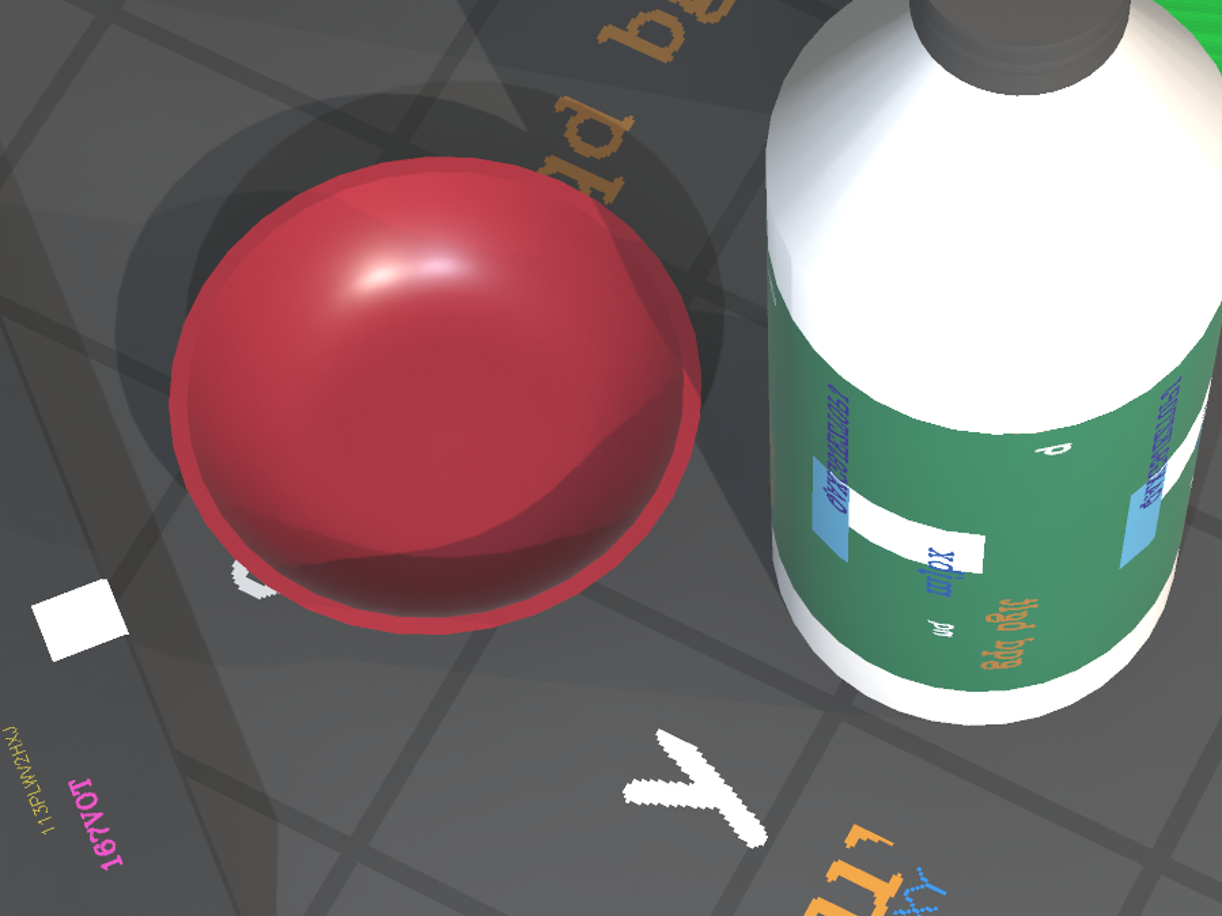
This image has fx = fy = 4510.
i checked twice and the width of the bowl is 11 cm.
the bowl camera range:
96 cm.
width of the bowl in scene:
11 cm.
